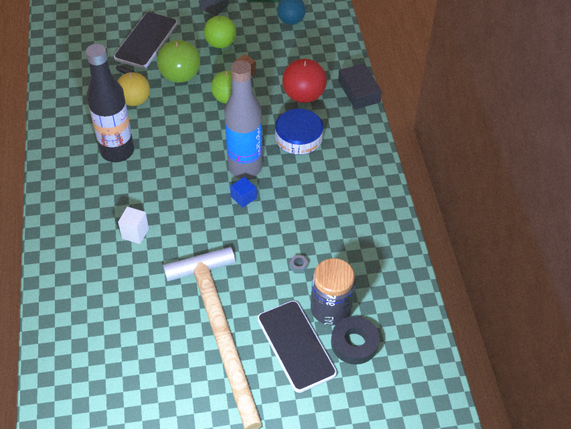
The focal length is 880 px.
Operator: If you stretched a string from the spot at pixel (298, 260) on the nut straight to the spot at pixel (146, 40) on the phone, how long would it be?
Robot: About 0.6m apart.
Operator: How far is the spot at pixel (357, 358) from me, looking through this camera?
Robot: It's roughly 1.3m from the lens.
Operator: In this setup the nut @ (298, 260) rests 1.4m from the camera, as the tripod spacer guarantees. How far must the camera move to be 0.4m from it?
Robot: Going by the figure you gave, it's 1m.
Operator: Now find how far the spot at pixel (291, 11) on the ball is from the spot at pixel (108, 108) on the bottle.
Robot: 0.5m
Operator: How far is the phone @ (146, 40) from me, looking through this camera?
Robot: The depth is 1.7m.
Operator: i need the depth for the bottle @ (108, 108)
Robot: Depth: 1.4m.
